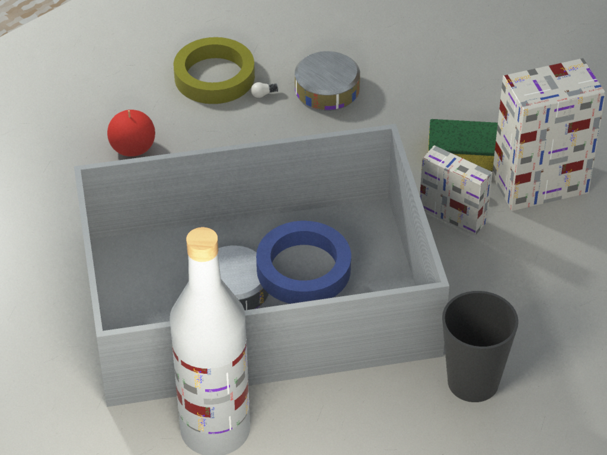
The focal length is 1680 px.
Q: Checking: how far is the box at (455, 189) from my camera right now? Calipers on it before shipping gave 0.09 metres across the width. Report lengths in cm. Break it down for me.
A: Real span ≈ 9.0 cm (from the question)
Opposite edges: (421, 174), (488, 205)
Span in the image = √((488 - 421)² + (205 - 174)²) = 74 px
Depth = focal length · real span / span in the image = 1680 · 9.0 / 74 = 204.3 cm
